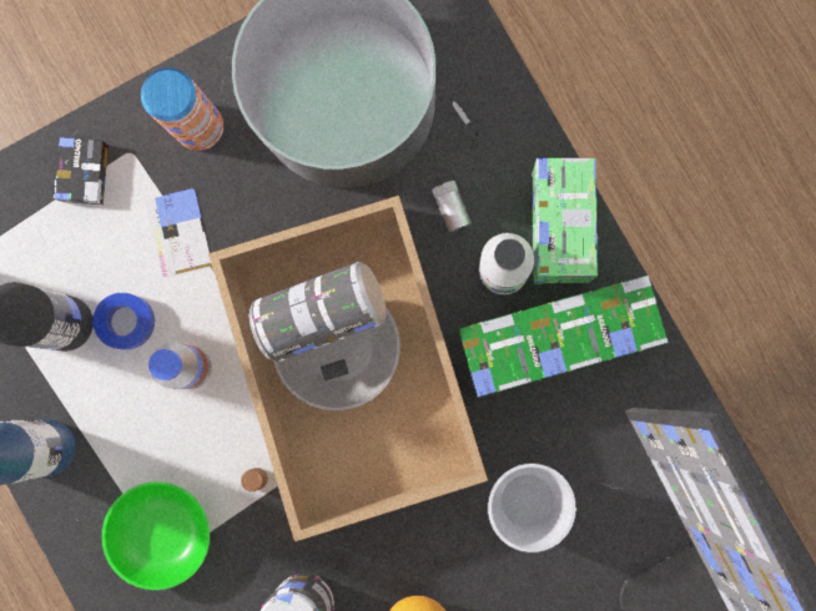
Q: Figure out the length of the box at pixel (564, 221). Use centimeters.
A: It measures roughly 12.6 centimetres.
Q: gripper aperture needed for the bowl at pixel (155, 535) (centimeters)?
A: 10.8 centimetres, roughly.
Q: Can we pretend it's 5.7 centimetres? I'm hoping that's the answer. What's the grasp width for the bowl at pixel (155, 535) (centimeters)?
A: Close to 10.8 centimetres.
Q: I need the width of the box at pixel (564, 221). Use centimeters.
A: Approximately 6.3 centimetres.
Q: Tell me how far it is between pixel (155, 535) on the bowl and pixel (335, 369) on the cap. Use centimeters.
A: approx 25.7 centimetres
